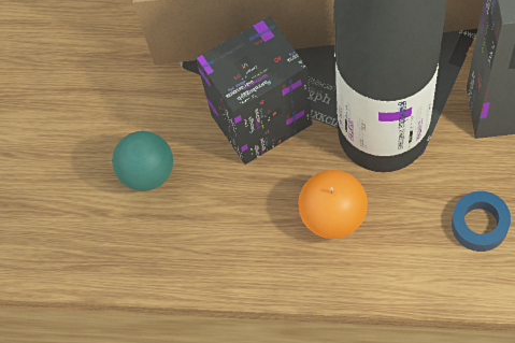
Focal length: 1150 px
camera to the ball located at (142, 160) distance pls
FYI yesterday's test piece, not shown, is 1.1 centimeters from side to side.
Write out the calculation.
Actual size ≈ 5.5 cm
Opposite edges: (112, 161), (172, 161)
Apparent size = 172 - 112 = 60 px
Depth = focal length · actual size / apparent size = 1150 · 5.5 / 60 = 105.4 cm
